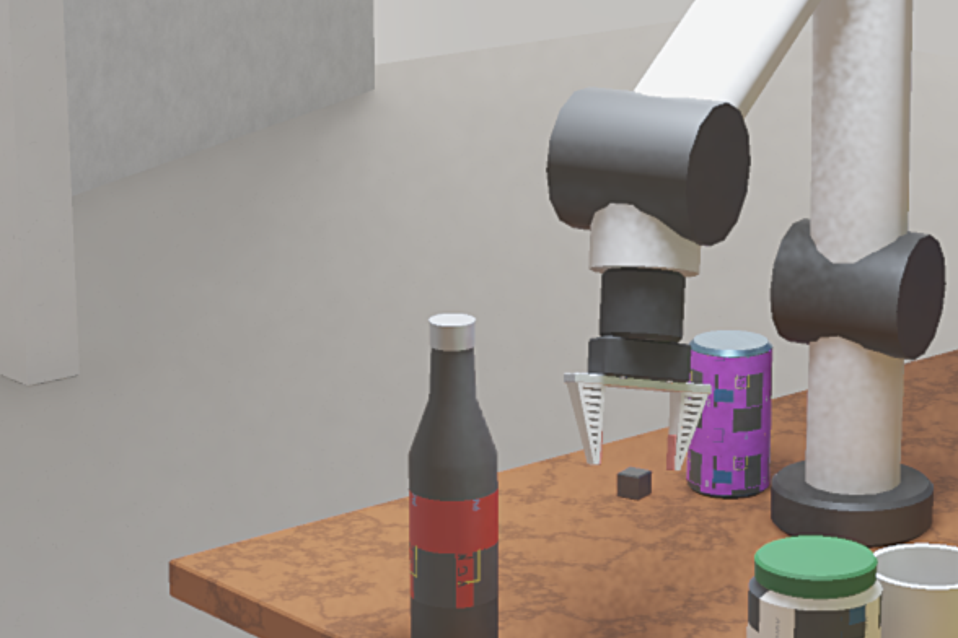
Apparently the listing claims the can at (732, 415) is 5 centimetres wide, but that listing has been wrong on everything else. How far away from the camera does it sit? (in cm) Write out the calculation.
Real span ≈ 5.4 cm
Edges: (700, 414), (769, 415)
Apparent span = √((769 − 700)² + (415 − 414)²) = 69 px
Focal length ≈ 2870 px
Distance = focal length × real span / apparent span = 2870 × 5.4 / 69 = 224.6 cm
